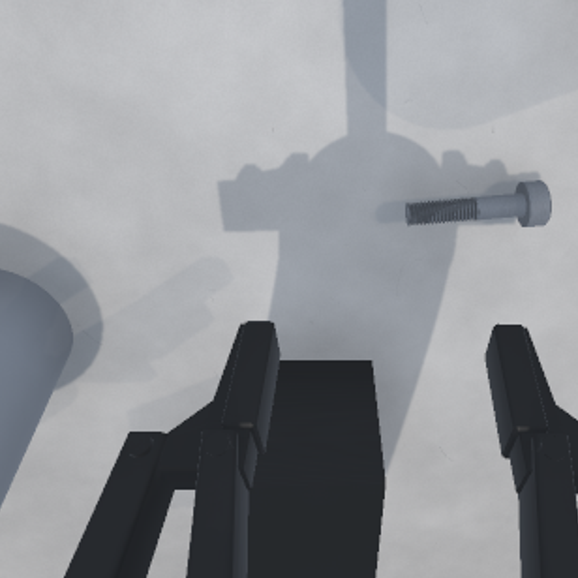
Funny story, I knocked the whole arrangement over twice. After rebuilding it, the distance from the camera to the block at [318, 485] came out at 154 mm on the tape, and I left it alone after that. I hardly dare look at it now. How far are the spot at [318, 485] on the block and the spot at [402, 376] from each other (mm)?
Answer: 63
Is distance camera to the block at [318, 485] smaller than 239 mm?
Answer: yep
